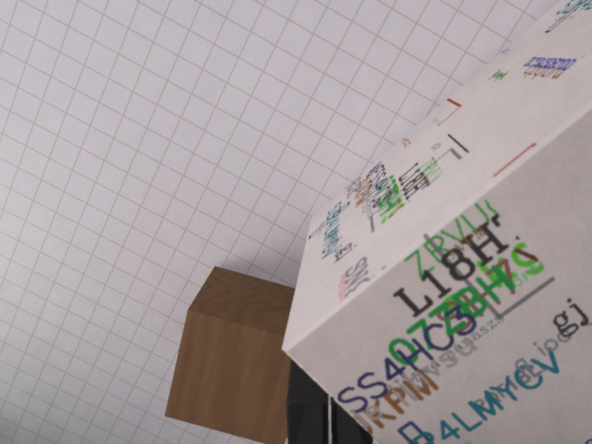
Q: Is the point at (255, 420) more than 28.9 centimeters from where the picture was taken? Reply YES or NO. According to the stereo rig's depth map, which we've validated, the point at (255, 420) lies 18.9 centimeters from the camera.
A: NO
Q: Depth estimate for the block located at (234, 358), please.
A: 18.2 centimeters
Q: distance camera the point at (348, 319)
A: 11 centimeters
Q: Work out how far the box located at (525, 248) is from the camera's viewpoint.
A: 10.2 centimeters
